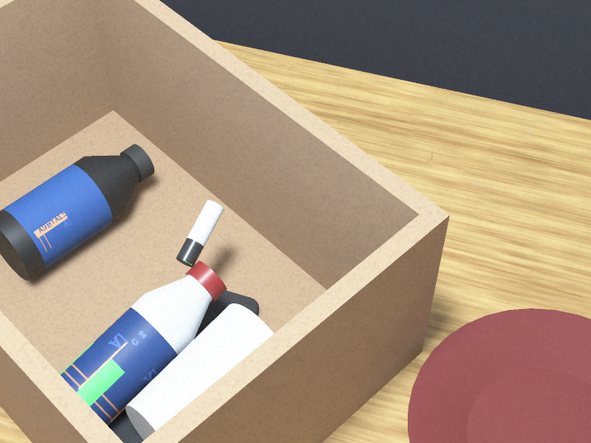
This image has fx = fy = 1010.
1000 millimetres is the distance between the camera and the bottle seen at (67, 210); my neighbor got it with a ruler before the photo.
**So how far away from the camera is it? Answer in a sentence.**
The bottle seen at (67, 210) is at a depth of 1000 millimetres.

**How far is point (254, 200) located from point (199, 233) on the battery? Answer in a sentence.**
In the real scene, point (199, 233) on the battery and point (254, 200) are separated by 108 millimetres, point to point.

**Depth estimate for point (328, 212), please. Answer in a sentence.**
Measured from the camera, point (328, 212) is 925 millimetres away.

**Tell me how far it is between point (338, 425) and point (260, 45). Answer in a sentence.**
Measured point to point, point (338, 425) and point (260, 45) are 722 millimetres apart.

